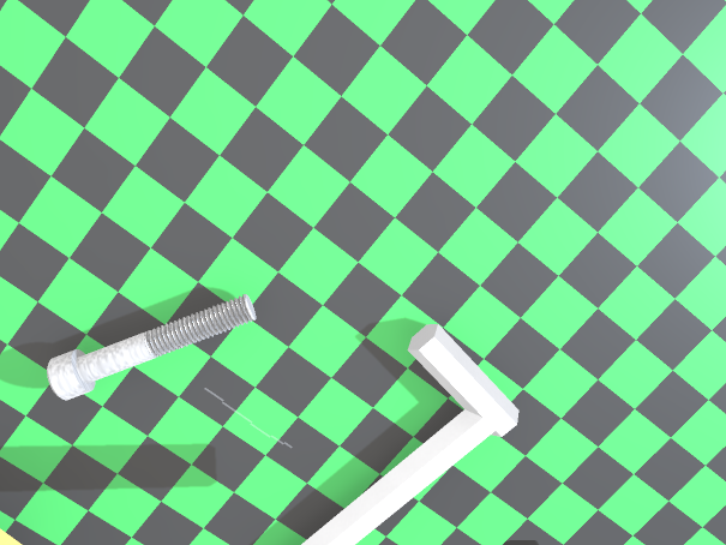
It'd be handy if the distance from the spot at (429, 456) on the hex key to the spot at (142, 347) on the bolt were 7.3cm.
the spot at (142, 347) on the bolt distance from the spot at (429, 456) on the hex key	6.6cm
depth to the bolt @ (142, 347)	13cm
